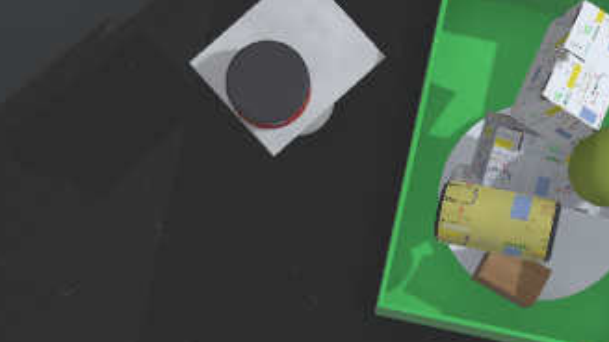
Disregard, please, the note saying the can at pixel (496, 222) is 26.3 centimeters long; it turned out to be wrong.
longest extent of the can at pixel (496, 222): 12.1 centimeters
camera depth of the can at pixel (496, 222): 111.3 centimeters
